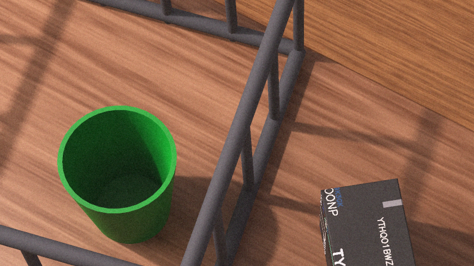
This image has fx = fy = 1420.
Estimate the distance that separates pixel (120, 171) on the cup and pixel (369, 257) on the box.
18.2 cm
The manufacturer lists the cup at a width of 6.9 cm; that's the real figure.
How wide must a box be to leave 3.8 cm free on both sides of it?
14.5 cm
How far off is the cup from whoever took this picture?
90.8 cm
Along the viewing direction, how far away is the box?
83.7 cm
